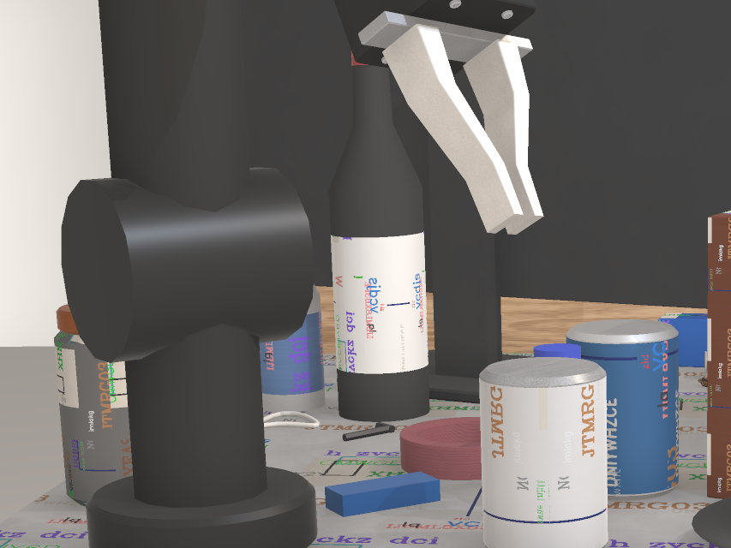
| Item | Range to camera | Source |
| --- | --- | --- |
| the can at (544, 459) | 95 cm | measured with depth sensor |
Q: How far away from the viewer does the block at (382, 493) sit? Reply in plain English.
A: That's 109.2 cm.
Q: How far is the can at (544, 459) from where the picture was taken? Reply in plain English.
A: The stated value is 95 cm.
